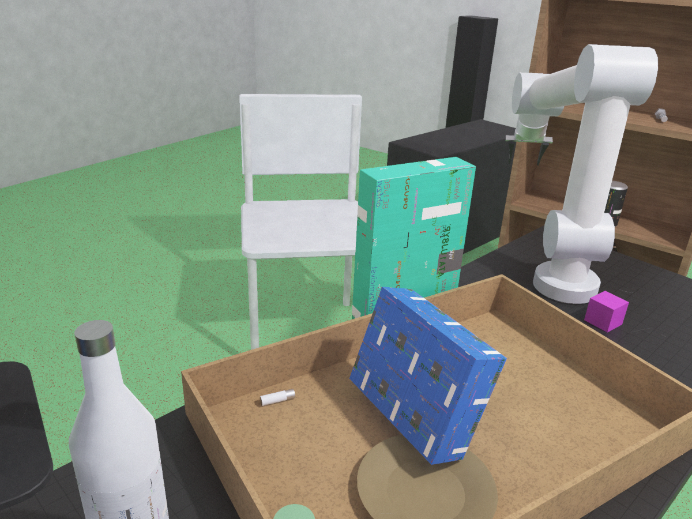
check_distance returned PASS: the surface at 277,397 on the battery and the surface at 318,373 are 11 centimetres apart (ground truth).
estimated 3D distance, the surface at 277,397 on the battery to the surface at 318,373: 11 centimetres
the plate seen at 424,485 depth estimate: 89 centimetres
